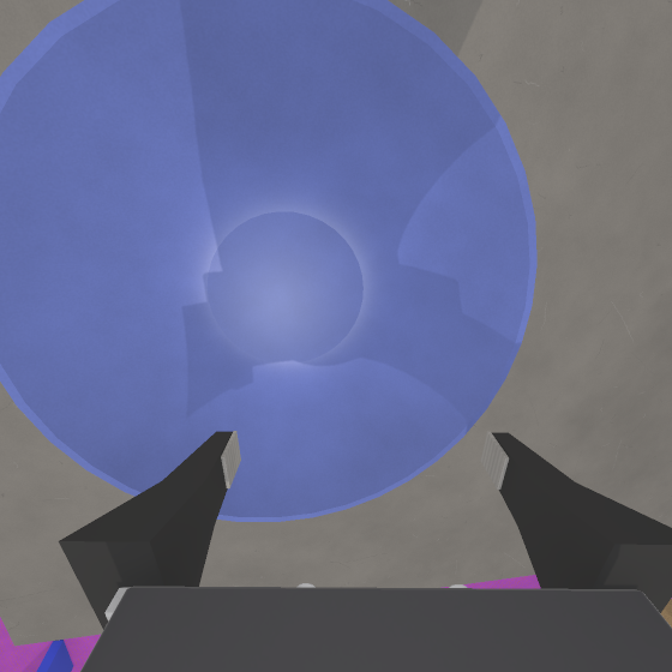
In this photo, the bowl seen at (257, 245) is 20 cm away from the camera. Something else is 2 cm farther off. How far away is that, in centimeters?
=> 22 cm
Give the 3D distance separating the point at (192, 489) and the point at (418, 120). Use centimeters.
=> 19.6 cm
